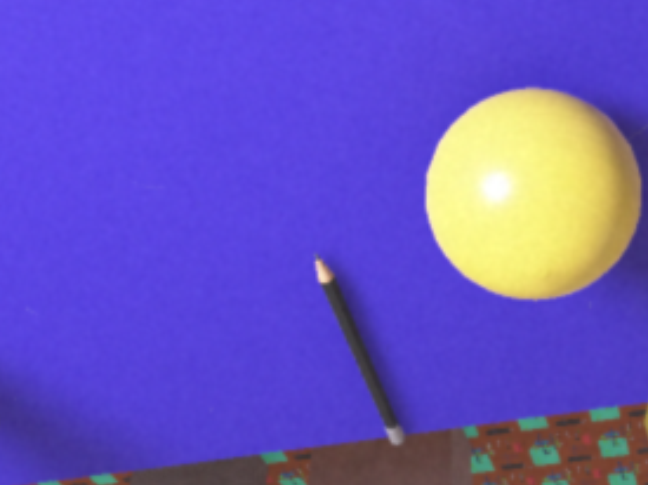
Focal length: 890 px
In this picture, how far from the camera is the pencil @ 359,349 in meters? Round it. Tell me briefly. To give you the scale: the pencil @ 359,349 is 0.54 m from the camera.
The camera is 0.54 m from the pencil @ 359,349.
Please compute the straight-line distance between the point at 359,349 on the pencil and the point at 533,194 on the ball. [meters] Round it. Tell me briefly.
Straight line: 0.22 m.
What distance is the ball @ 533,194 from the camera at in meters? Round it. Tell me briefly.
0.34 m.
